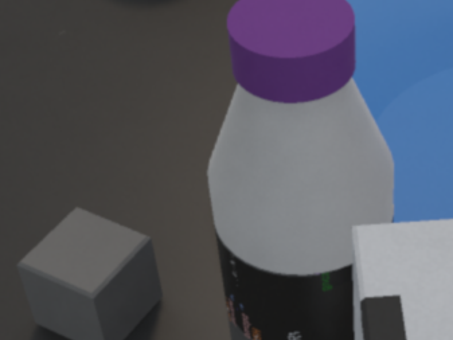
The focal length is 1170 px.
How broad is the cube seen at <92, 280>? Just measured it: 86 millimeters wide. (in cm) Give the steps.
Actual size ≈ 8.6 cm (as stated)
No estimate is needed, so the answer is 8.6 cm.
